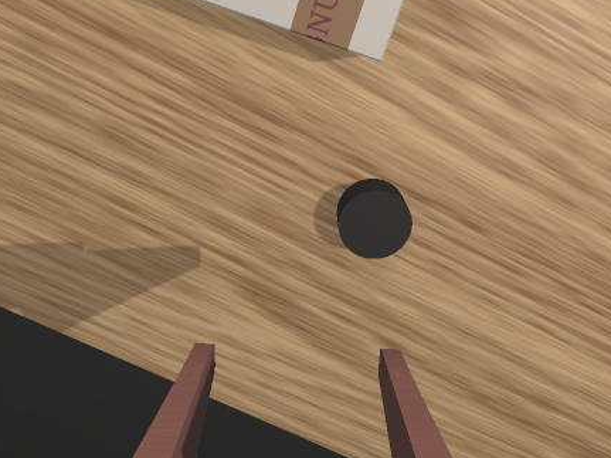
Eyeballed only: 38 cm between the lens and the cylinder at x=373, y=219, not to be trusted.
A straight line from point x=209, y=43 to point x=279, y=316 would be 16.4 cm long.
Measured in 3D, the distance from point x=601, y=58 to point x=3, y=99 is 31.2 cm.
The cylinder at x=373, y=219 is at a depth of 28.3 cm.
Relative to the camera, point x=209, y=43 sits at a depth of 27.4 cm.
